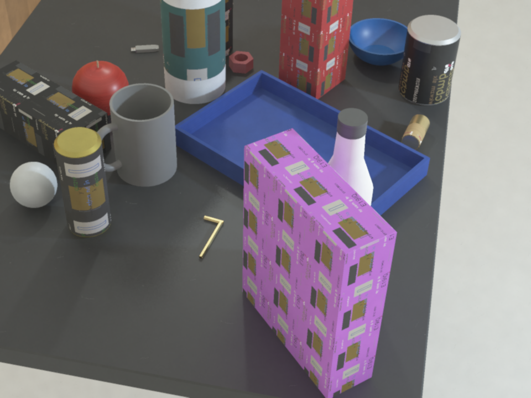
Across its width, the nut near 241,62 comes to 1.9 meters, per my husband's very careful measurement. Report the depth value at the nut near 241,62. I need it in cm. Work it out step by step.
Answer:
1.9 meters can't be right, so I'll go by the picture.
True size ≈ 3.5 cm
Opposite edges: (229, 62), (253, 62)
Size in pixels = 253 - 229 = 24 px
Focal length ≈ 920 px
Distance from the camera = focal length · true size / size in pixels = 920 · 3.5 / 24 = 134.2 cm
